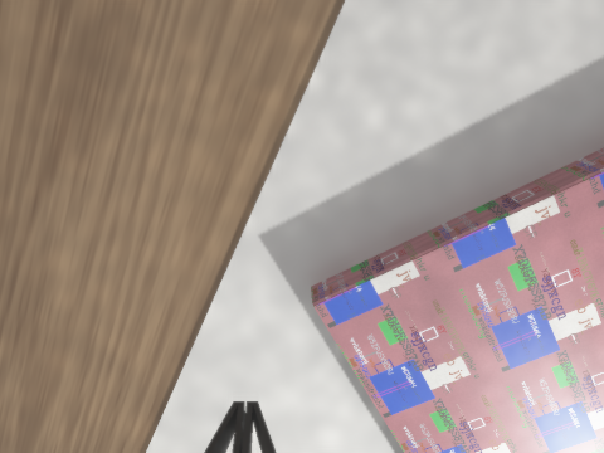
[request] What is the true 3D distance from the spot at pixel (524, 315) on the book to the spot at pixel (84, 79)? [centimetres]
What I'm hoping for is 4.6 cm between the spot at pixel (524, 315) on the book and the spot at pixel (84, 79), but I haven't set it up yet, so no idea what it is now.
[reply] 19.3 cm
